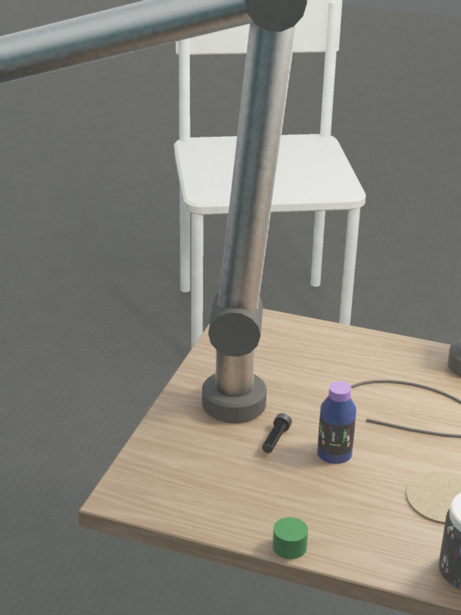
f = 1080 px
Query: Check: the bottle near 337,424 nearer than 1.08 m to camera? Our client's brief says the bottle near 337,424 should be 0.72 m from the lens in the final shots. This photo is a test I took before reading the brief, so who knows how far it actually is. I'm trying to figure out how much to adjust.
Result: no
